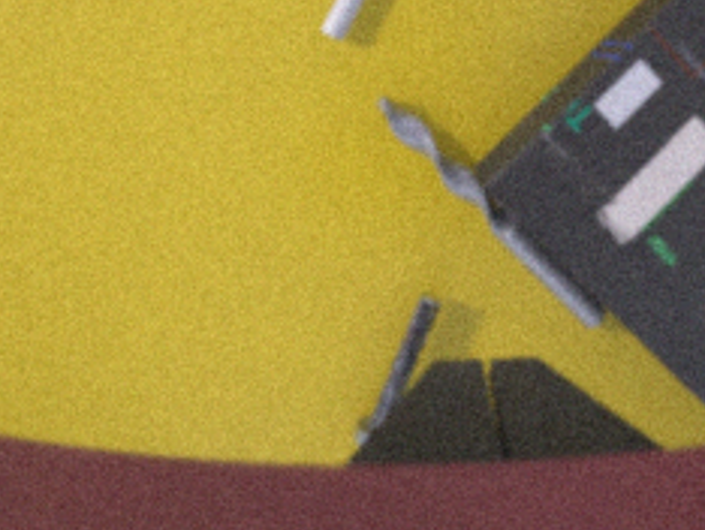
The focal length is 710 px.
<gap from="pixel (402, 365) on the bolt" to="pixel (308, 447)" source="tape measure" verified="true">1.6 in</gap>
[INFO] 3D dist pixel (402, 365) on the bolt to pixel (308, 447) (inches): 1.6
